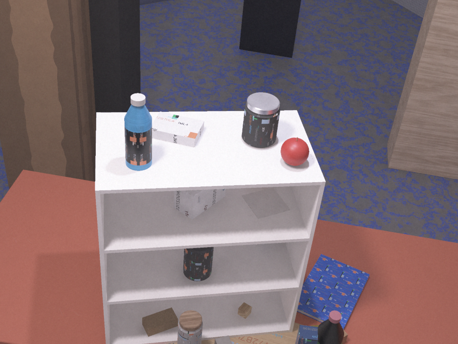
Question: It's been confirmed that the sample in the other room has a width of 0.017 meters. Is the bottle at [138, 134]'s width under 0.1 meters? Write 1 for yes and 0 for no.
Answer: 1

